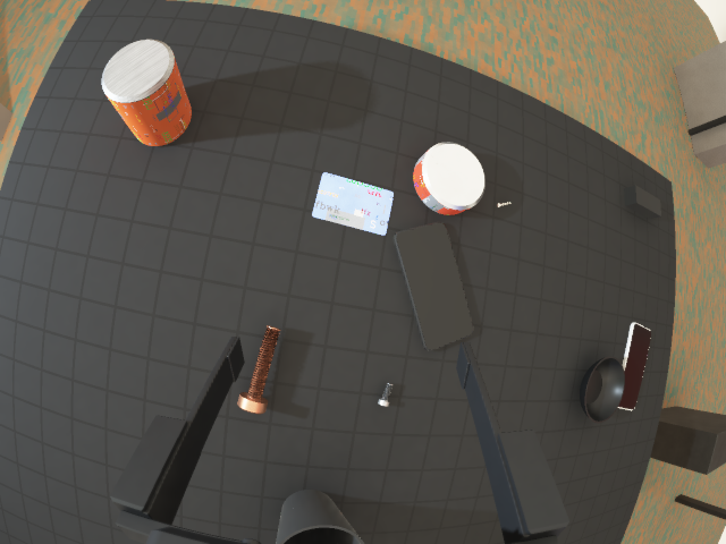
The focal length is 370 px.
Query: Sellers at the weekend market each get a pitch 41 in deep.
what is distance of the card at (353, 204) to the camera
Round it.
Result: about 16 in
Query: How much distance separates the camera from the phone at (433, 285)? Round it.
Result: about 16 in
